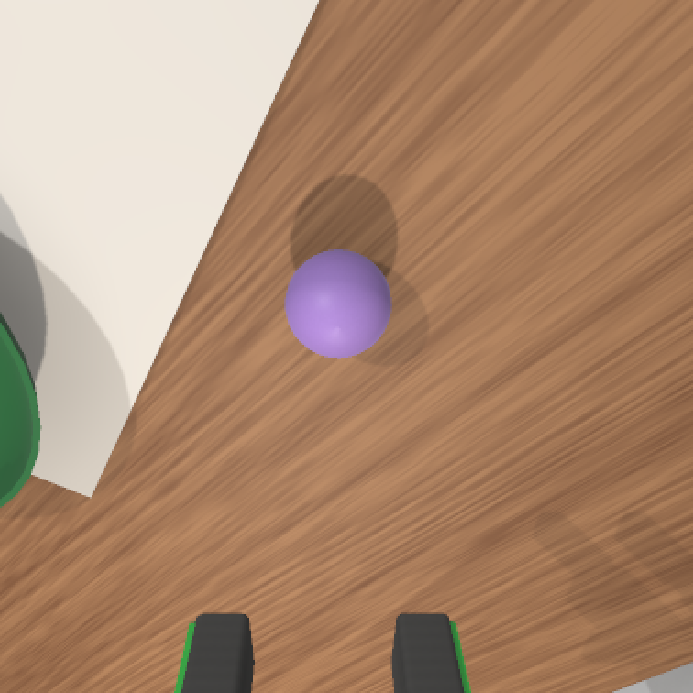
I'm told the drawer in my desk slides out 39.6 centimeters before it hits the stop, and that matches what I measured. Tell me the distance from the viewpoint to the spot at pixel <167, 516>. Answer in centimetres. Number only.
30

